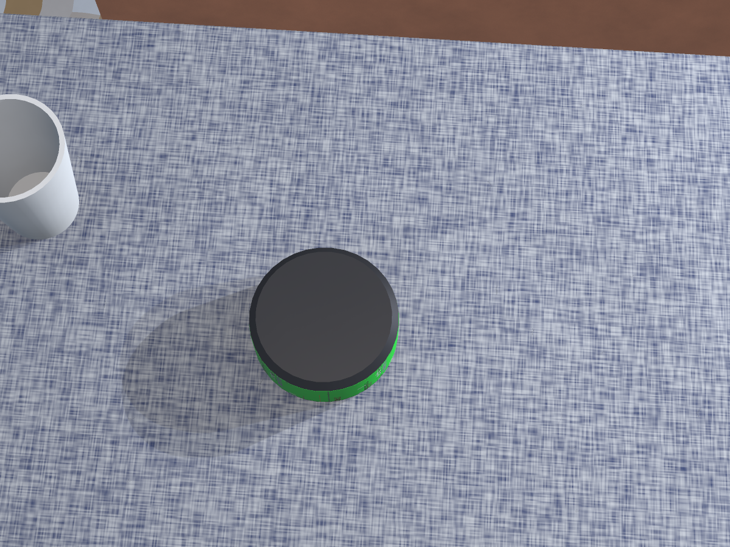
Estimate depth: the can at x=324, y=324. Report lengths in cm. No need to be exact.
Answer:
71 centimetres
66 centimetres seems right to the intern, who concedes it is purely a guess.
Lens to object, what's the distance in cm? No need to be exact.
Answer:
71 centimetres
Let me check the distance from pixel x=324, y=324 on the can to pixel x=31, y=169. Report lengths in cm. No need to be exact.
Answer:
21 centimetres
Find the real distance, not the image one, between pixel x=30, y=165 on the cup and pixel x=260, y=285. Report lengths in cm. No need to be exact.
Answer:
17 centimetres
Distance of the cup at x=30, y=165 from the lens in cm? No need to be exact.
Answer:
76 centimetres
